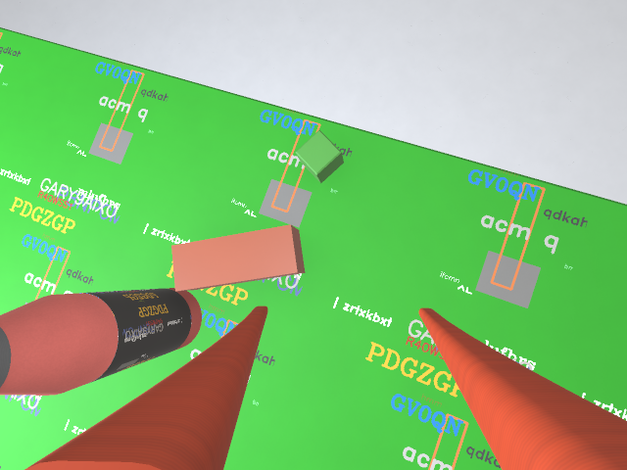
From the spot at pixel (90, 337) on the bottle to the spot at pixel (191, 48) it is 129cm.
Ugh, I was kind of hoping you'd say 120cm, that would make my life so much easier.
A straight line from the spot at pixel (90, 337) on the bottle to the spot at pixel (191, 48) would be 129cm long.
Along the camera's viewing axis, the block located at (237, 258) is 22cm out.
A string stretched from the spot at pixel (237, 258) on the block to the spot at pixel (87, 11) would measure 158cm.
